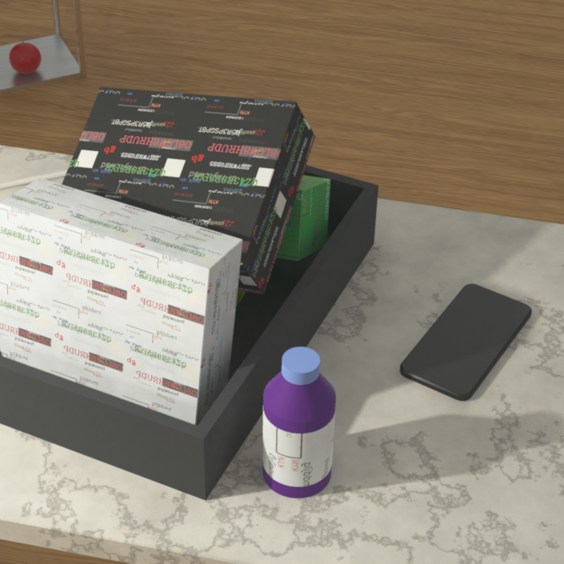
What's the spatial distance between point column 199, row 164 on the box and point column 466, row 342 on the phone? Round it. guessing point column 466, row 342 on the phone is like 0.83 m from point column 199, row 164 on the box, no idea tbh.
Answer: 0.3 m
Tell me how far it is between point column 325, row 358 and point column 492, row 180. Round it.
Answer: 1.46 m
